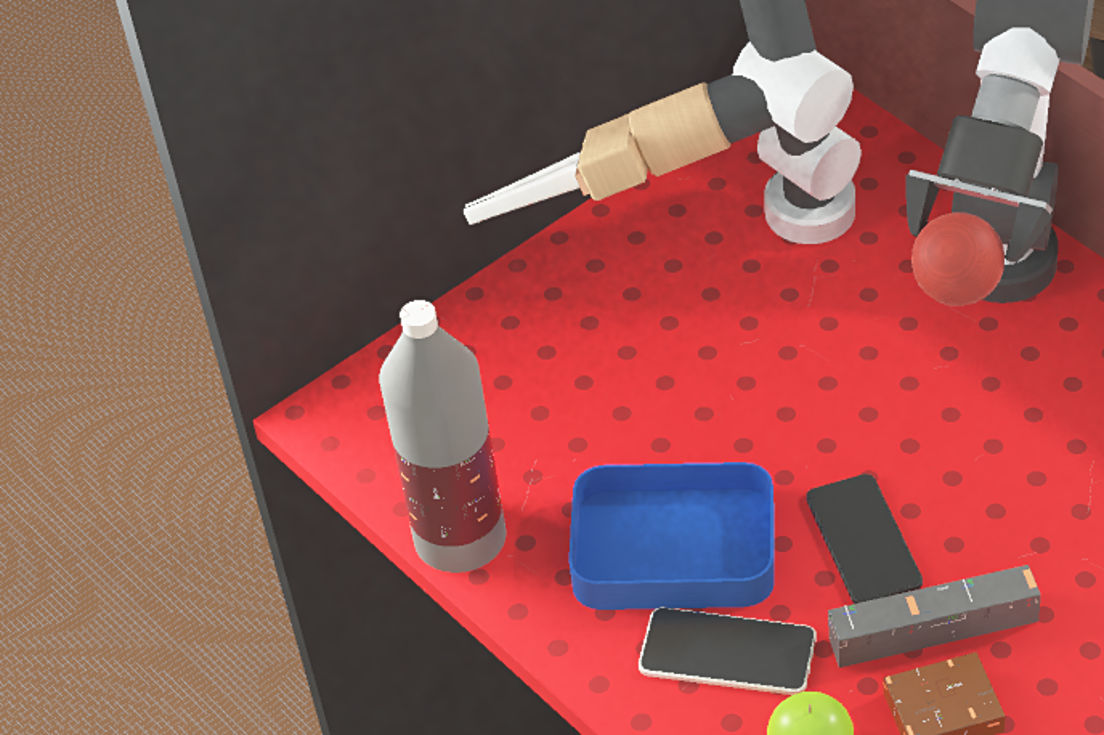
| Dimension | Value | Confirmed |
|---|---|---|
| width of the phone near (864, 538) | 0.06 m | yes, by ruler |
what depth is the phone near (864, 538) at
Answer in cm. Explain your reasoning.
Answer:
Actual span = 6.0 cm (given)
Opposite edges: (832, 554), (896, 524)
Span in pixels = sqrt((896 - 832)^2 + (554 - 524)^2) = 71 px
Focal length: about 2590 px
Depth = focal length * actual span / span in pixels = 2590 * 6.0 / 71 = 218.9 cm
